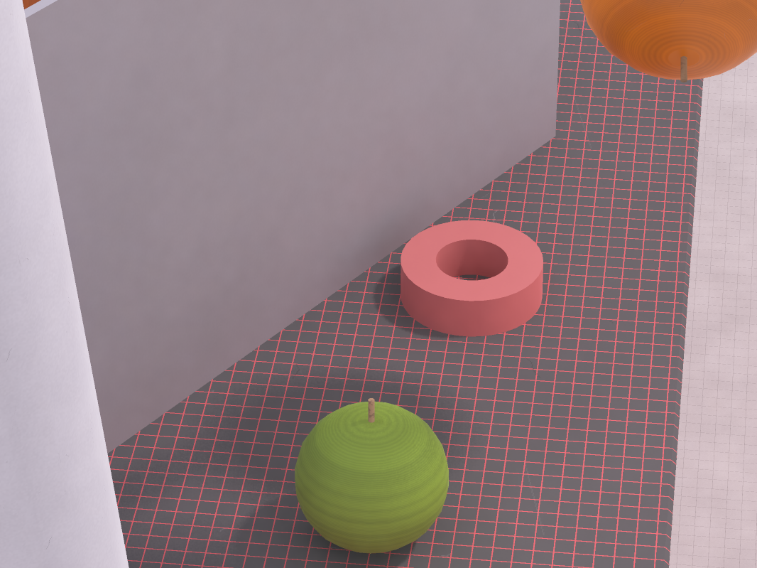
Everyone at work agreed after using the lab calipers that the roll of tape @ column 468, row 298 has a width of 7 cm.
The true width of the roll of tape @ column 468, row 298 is 7 cm.
